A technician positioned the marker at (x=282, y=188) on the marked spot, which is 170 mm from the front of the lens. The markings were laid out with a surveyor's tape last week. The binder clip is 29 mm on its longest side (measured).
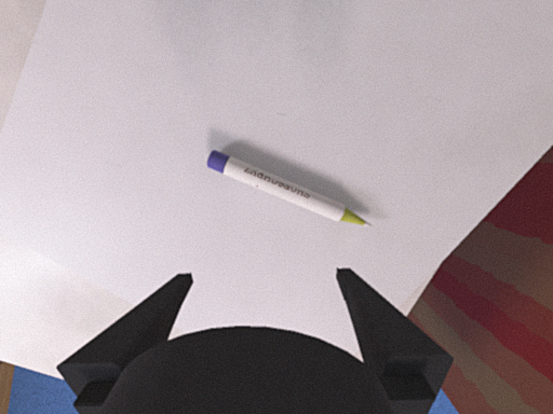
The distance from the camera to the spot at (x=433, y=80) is 165 mm.
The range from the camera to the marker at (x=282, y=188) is 170 mm.
